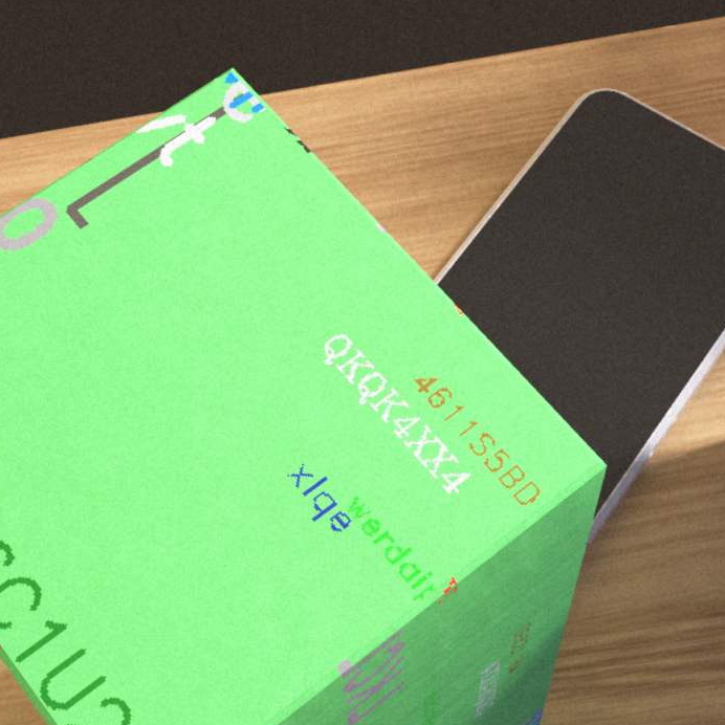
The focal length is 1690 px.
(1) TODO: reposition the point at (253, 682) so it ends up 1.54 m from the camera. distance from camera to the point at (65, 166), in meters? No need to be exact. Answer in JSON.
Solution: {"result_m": 0.46}
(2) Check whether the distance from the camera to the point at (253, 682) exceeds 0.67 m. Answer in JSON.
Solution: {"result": false}
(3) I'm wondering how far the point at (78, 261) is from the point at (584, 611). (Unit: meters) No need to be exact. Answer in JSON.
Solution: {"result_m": 0.22}
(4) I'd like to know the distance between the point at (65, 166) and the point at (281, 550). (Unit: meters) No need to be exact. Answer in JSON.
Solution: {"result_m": 0.29}
